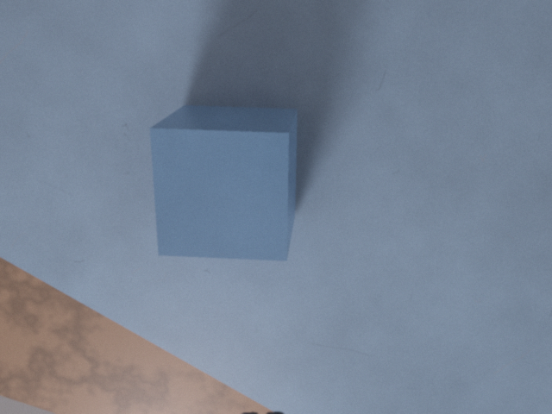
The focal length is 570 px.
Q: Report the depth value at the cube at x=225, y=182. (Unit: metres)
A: 0.187 m
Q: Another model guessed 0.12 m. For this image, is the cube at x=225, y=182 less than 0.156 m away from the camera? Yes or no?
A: No
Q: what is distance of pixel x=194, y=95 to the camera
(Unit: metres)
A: 0.223 m
